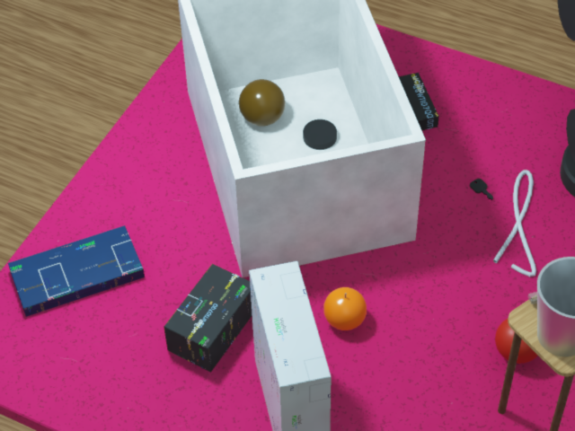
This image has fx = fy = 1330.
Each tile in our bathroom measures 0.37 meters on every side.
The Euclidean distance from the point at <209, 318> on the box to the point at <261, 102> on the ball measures 0.4 meters.
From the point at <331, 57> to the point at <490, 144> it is 0.3 meters.
